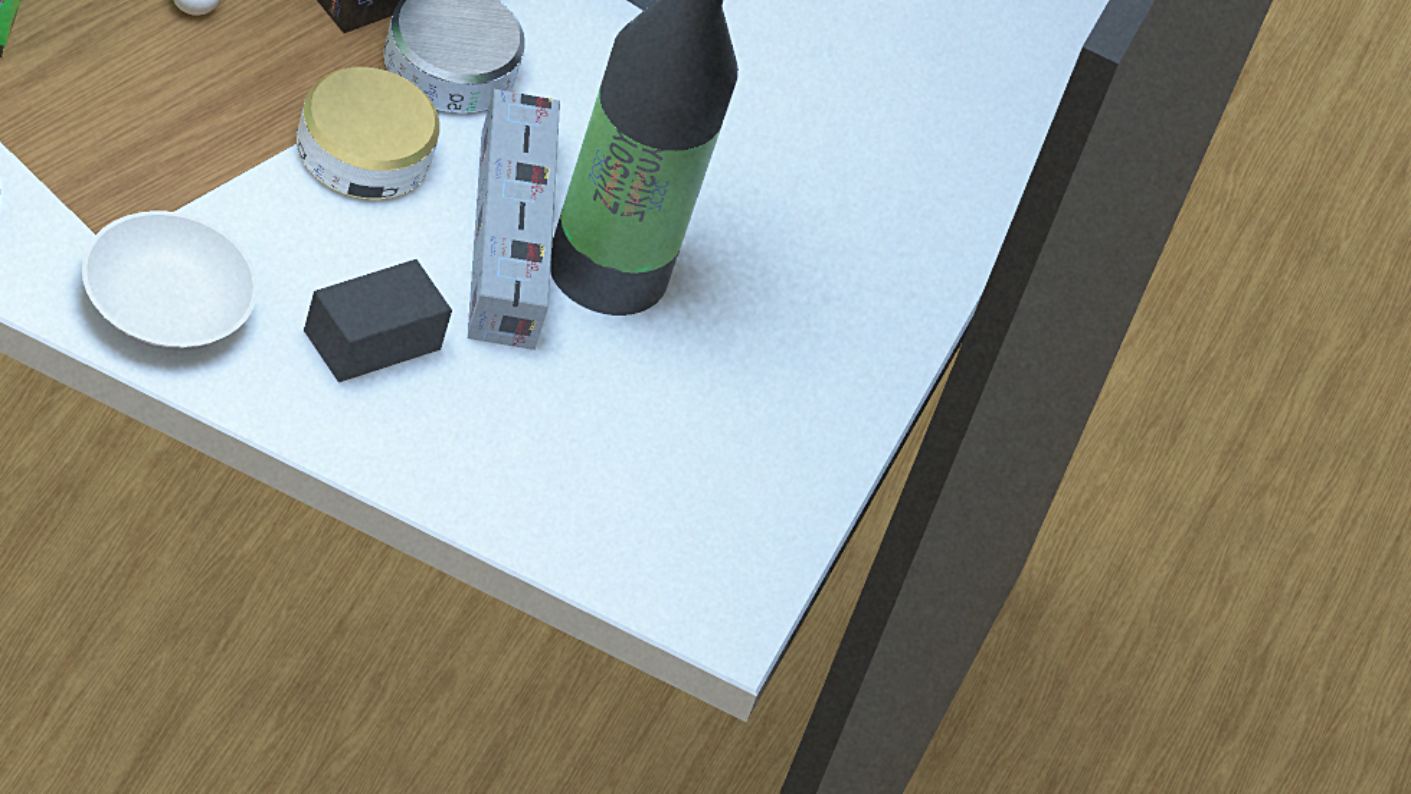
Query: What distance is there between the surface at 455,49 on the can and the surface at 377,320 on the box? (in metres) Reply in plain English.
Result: I get 0.24 m.
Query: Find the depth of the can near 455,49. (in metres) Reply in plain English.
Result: Close to 3.43 m.
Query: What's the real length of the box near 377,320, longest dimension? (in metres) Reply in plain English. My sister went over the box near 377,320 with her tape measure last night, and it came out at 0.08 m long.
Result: 0.08 m.
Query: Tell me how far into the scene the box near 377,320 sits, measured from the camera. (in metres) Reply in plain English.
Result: Depth: 3.18 m.
